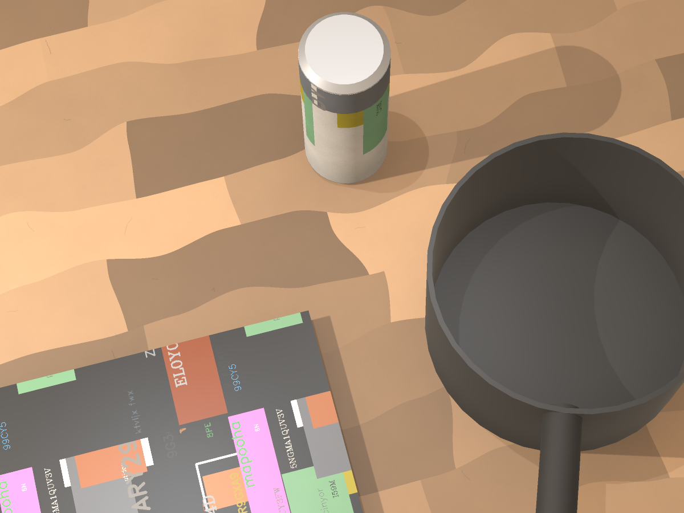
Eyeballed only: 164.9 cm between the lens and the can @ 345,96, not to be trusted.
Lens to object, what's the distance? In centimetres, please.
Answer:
91 centimetres
